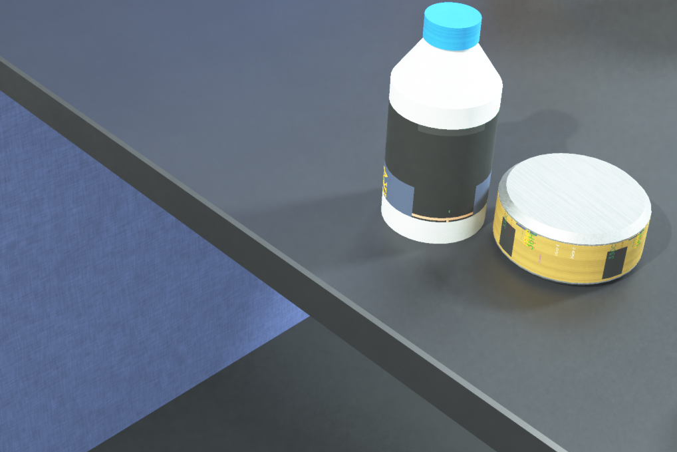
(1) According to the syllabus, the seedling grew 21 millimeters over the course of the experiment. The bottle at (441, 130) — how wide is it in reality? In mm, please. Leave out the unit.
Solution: 59
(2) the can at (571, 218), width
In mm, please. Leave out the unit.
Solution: 82
